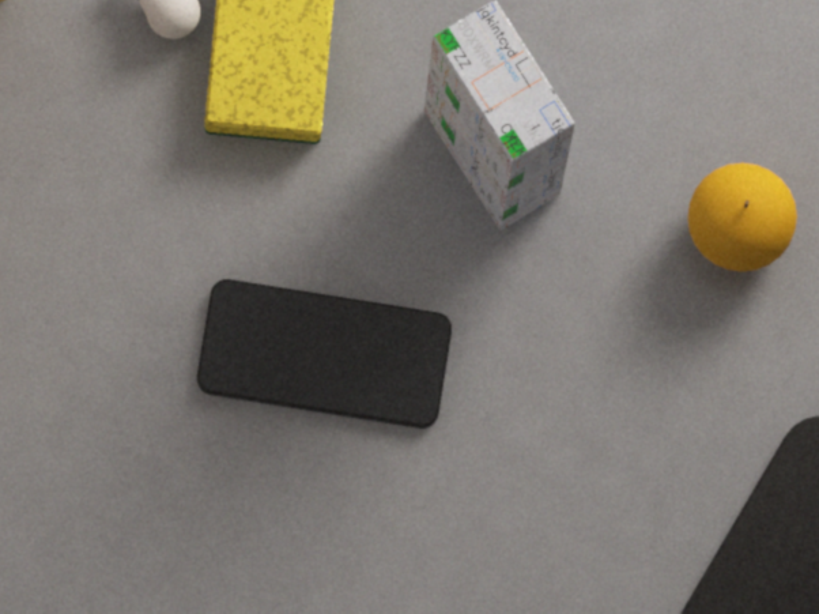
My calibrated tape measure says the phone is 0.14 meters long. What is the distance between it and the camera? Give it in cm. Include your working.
True span ≈ 14.0 cm, as given
Edge pixels: (204, 334), (443, 372)
Span in the image = √((443 − 204)² + (372 − 334)²) = 242 px
Focal length ≈ 7060 px
Depth = focal length × true span ÷ span in the image = 7060 × 14.0 ÷ 242 = 408.4 cm
